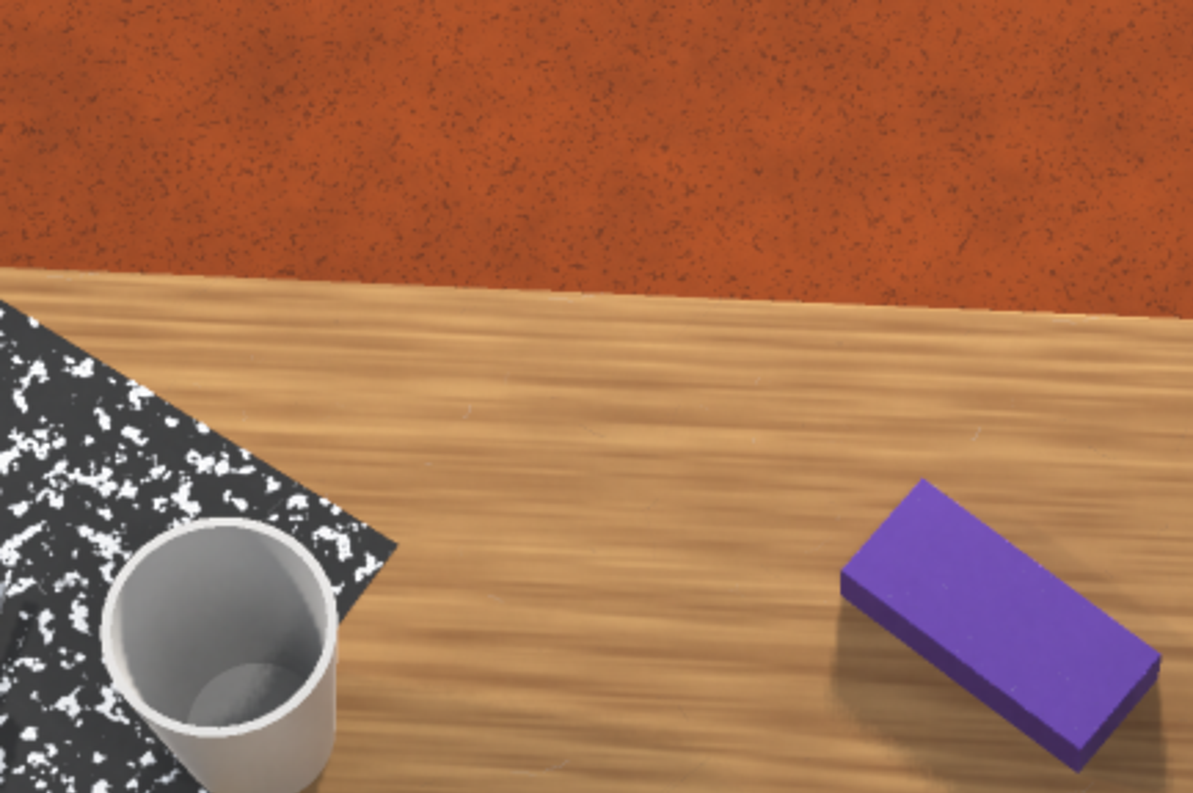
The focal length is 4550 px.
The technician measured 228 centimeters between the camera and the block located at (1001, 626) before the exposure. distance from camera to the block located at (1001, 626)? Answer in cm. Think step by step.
Distance: about 228.0 cm (your figure)
No estimate is needed, so the answer is 228.0 cm.
